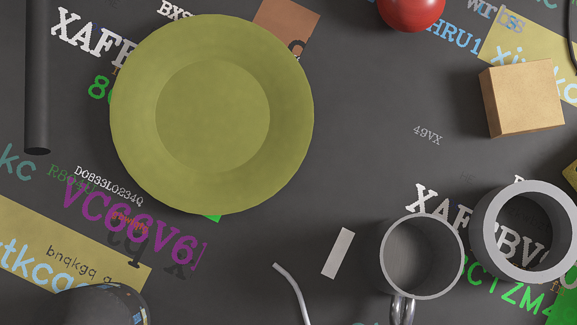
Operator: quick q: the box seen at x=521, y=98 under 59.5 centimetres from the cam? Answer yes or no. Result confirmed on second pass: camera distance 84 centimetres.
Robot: no
